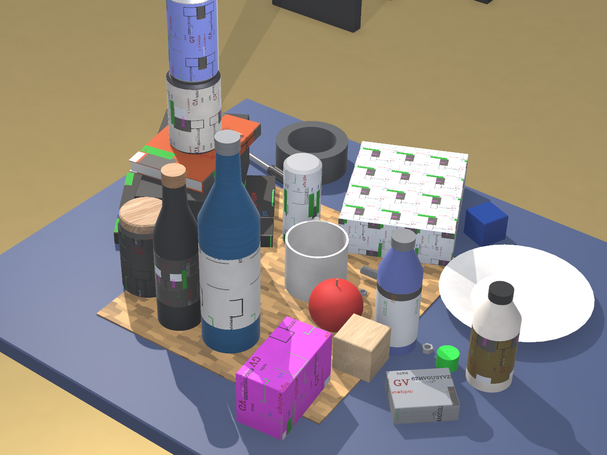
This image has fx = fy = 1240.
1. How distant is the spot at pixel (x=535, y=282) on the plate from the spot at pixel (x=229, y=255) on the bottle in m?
about 0.47 metres
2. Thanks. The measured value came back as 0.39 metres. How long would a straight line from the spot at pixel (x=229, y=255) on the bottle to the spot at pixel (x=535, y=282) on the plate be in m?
0.39 metres
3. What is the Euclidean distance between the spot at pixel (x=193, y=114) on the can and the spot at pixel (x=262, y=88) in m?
about 1.7 metres
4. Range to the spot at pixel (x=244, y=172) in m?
about 1.53 metres
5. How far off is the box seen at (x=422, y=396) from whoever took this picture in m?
about 1.24 metres
